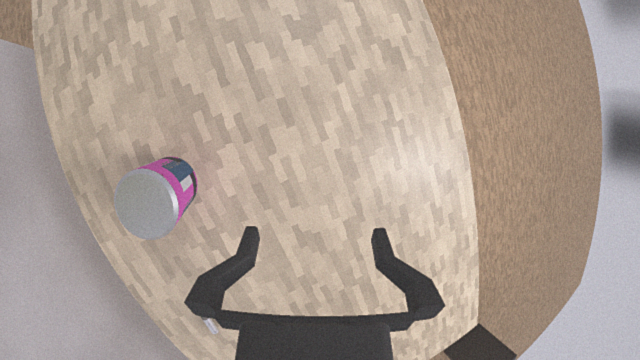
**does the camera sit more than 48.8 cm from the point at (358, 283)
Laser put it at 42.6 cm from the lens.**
No.

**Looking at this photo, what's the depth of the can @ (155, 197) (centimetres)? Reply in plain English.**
The camera is 21.3 cm from the can @ (155, 197).

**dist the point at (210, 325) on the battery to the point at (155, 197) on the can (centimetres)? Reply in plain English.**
26.5 cm

